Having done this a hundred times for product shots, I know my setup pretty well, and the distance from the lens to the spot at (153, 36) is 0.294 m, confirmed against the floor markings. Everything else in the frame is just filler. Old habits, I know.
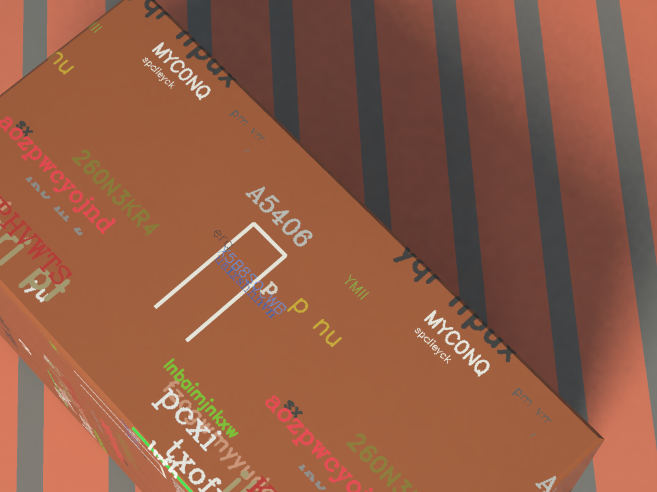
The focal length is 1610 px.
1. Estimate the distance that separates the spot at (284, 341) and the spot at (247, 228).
0.022 m
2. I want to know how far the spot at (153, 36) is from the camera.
0.294 m
